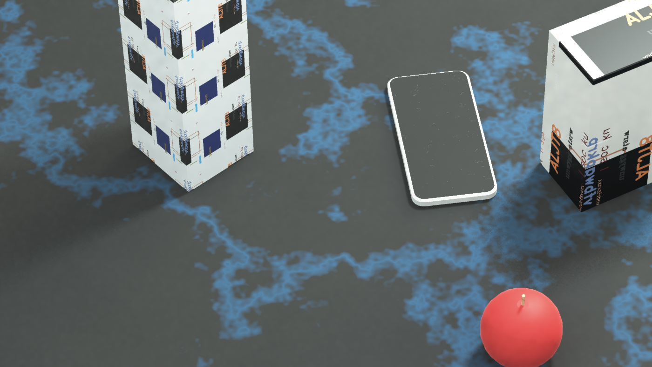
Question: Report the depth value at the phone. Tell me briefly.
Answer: The phone has a depth from the camera of 2.06 m.

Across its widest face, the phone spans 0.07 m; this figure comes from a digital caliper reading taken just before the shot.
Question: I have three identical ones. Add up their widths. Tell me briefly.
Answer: That would be 0.21 m.

